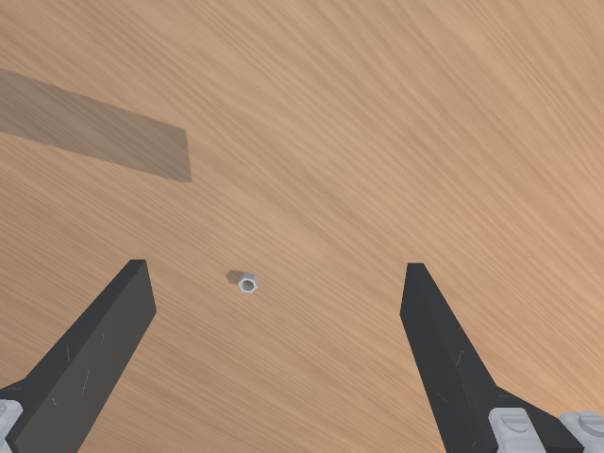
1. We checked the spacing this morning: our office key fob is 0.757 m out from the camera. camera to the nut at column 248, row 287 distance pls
Roughly 0.209 m
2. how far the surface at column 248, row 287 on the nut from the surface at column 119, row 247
Roughly 0.074 m
